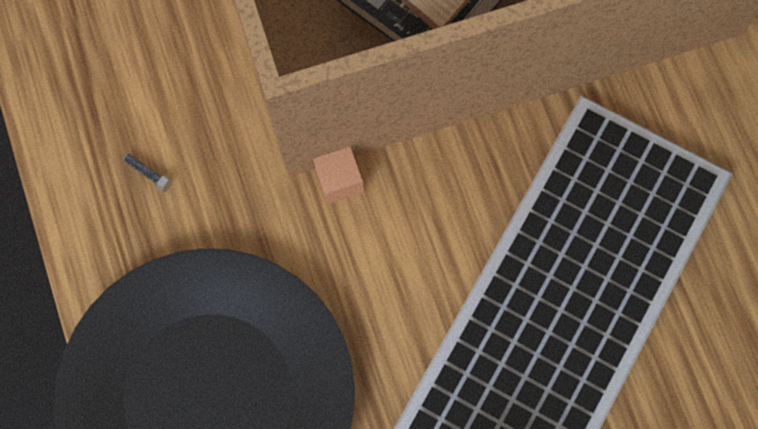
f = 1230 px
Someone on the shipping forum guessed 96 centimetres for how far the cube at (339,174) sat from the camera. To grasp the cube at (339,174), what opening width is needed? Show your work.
Depth: about 92.6 cm
Edge pixels: (320, 181), (357, 168)
Size in the image = sqrt((357 - 320)^2 + (181 - 168)^2) = 39 px
Actual size = depth * size in the image / focal length = 92.6 * 39 / 1230 = 2.9 cm
